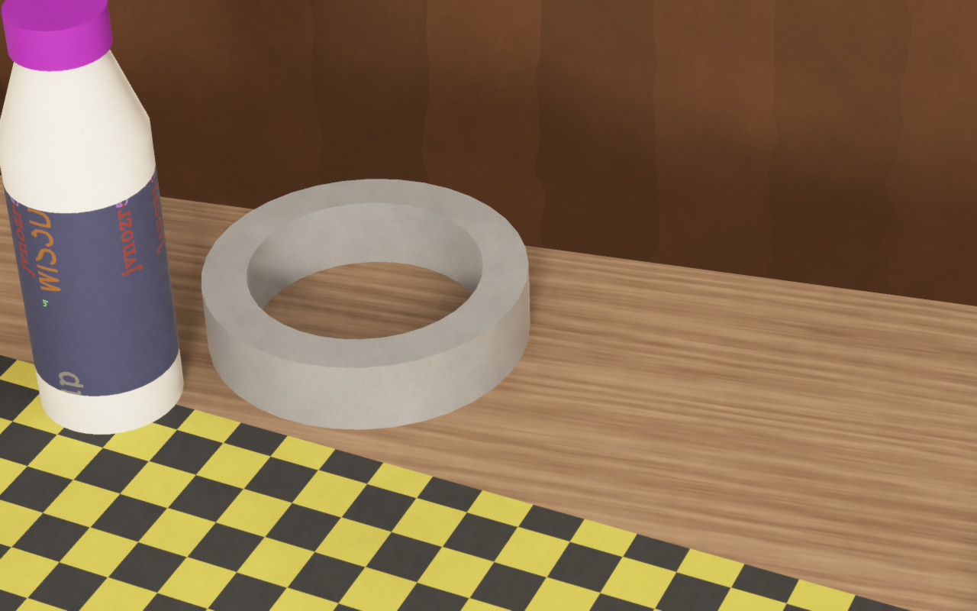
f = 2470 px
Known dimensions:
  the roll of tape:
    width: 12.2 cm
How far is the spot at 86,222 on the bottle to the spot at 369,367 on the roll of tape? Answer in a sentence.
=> The vector from the spot at 86,222 on the bottle to the spot at 369,367 on the roll of tape has a length of 11.5 cm.
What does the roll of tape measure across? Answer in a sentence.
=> The span of the roll of tape from edge to edge is 12.2 cm.
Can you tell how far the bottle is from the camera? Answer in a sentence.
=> The z-distance from the camera to the bottle is 85.7 cm.
